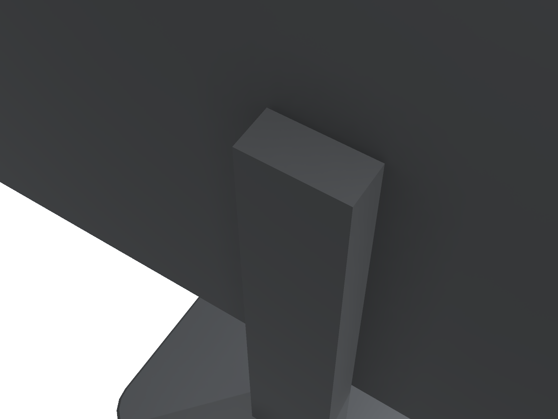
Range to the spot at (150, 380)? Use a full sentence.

Along the camera's viewing axis, the spot at (150, 380) is 57.3 centimeters out.

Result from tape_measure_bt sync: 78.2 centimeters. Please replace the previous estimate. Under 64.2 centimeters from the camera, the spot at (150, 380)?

Nope.

